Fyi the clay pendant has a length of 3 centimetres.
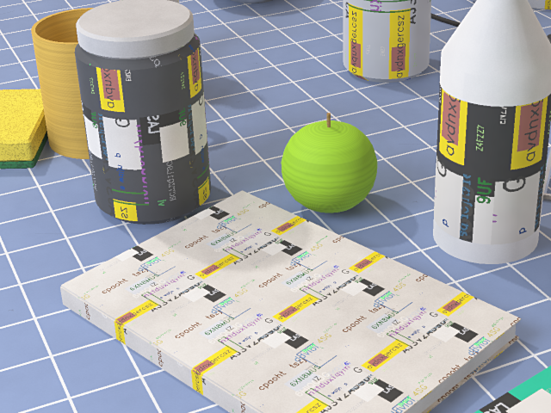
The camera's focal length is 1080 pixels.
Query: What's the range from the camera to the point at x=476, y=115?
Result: 64.5 centimetres
